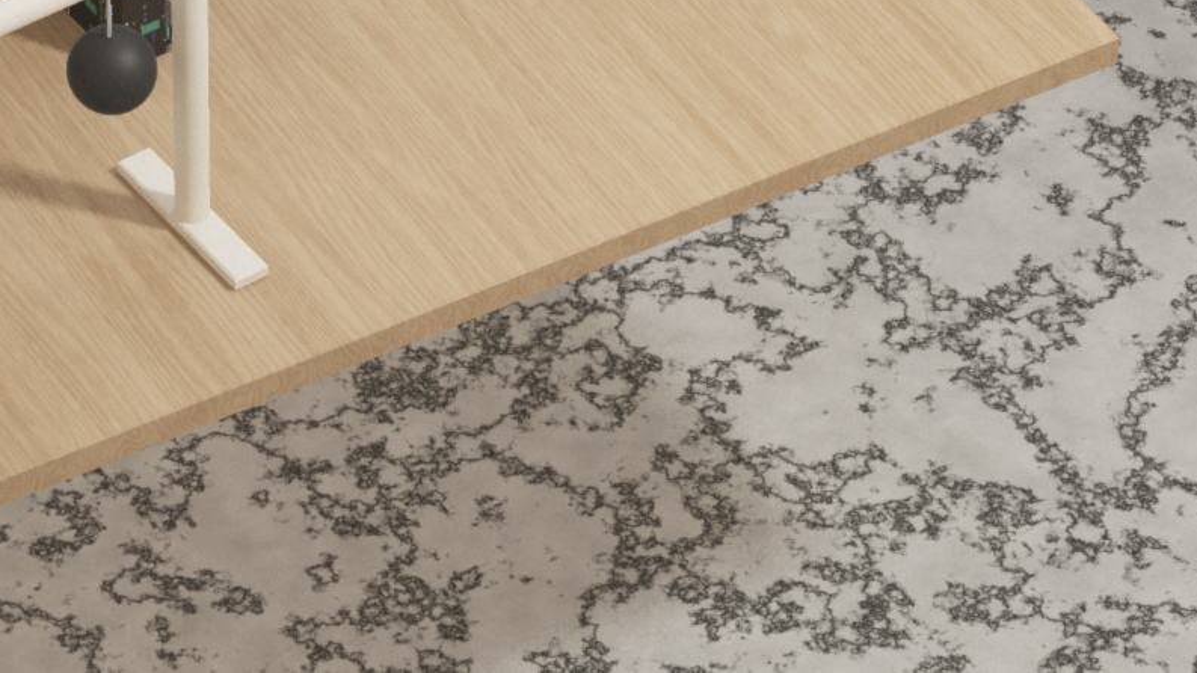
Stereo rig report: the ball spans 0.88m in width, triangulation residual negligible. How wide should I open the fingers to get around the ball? It looks closer to 0.06m, so I'd double-check that 0.88m.
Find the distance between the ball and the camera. ~4.46m.
